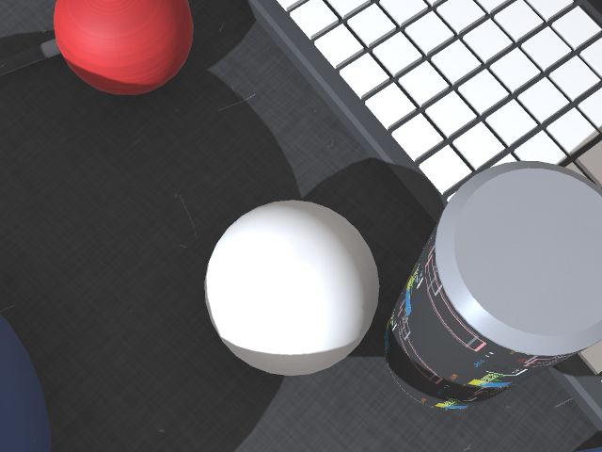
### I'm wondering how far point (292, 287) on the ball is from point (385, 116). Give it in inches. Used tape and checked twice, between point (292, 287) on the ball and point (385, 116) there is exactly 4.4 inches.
4.4

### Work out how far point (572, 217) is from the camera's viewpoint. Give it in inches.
8

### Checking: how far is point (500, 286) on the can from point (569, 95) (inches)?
7.3

